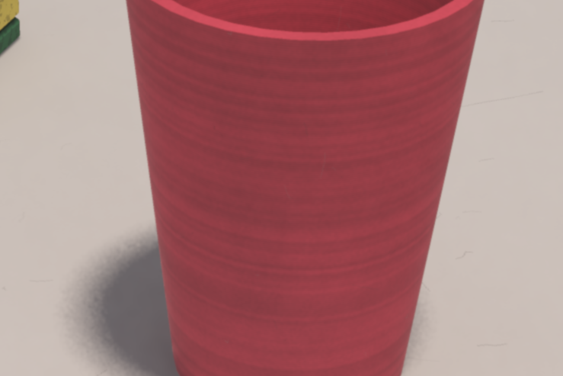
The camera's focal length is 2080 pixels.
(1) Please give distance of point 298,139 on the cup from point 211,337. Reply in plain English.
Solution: ~57 mm
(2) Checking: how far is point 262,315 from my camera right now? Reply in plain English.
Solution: The camera is 410 mm from point 262,315.
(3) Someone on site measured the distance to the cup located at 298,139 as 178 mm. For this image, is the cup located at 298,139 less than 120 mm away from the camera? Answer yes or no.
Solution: No.
